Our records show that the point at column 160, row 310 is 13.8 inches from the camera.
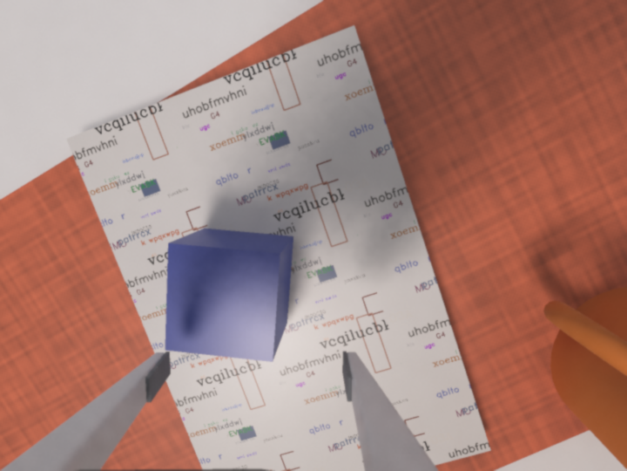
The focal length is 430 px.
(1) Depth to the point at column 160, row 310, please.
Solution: 13.8 inches
